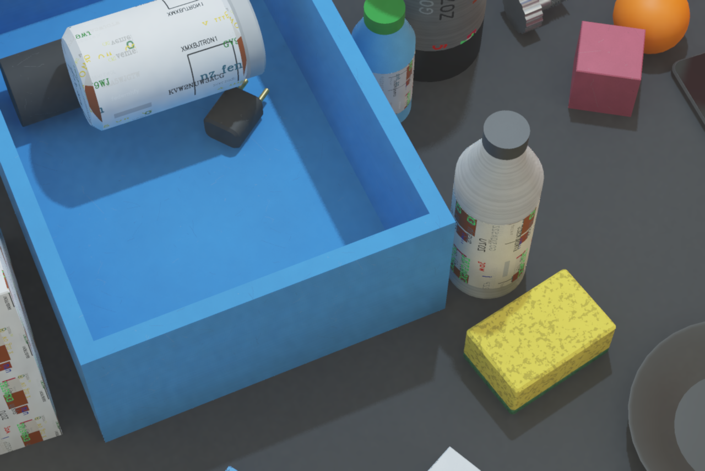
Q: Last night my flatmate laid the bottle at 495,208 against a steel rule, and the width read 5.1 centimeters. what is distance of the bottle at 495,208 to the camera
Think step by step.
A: Actual size ≈ 5.1 cm (given)
Edges: (452, 197), (537, 211)
Apparent size = √((537 − 452)² + (211 − 197)²) = 86 px
Focal length ≈ 1570 px
Depth = focal length × actual size ÷ apparent size = 1570 × 5.1 ÷ 86 = 93.1 cm
